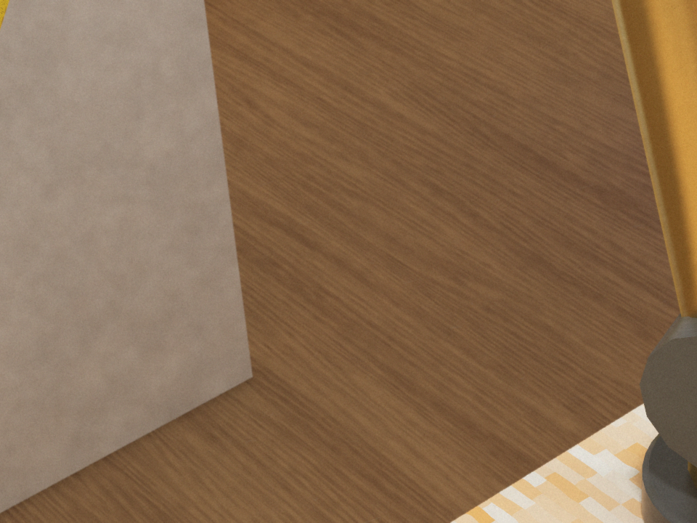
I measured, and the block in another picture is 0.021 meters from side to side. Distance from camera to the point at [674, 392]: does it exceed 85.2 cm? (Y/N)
Y
